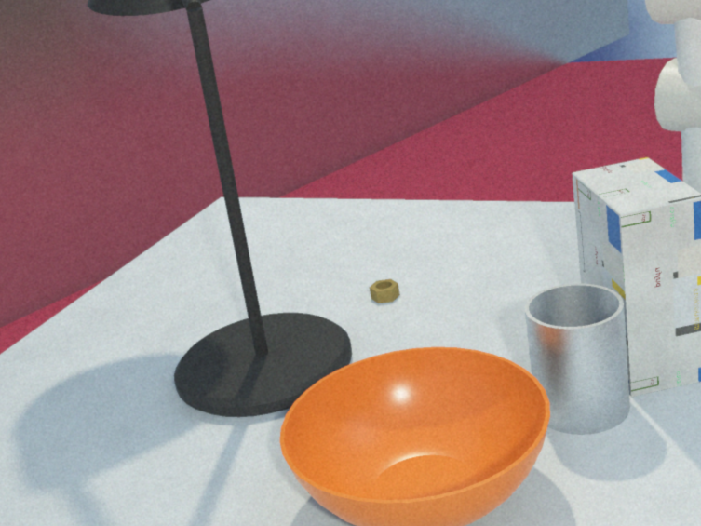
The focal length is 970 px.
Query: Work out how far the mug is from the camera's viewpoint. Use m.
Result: Around 0.692 m.
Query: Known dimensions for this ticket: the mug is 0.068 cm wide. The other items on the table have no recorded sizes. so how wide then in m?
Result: About 0.068 m, going by the photo. Is 0.068 cm a typo?
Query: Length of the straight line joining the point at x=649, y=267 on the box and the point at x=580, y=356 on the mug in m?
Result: Around 0.086 m.
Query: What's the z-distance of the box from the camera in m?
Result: Around 0.712 m.
